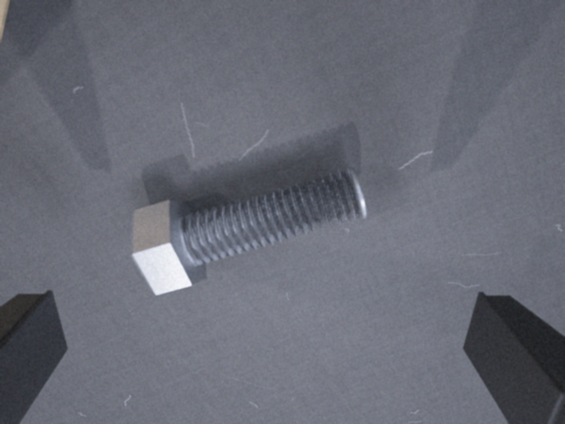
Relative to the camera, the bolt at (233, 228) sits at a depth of 4.3 inches.
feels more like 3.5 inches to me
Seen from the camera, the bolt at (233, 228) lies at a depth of 4.3 inches.
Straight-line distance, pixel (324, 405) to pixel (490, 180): 4.6 inches.
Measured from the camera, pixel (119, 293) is 5.5 inches away.
